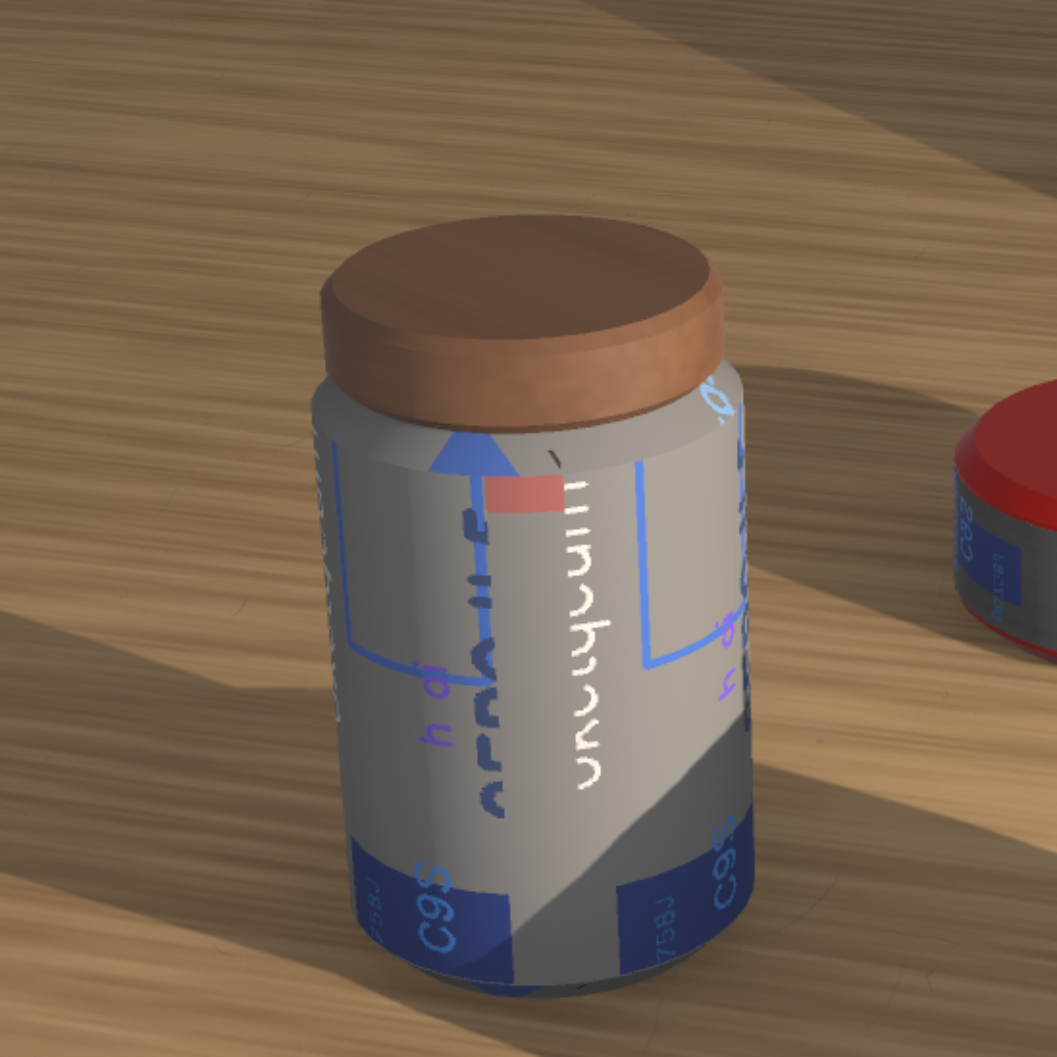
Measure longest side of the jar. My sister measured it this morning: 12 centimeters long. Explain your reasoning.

Actual span ≈ 12.0 cm (your figure)
Answer: 12.0 cm
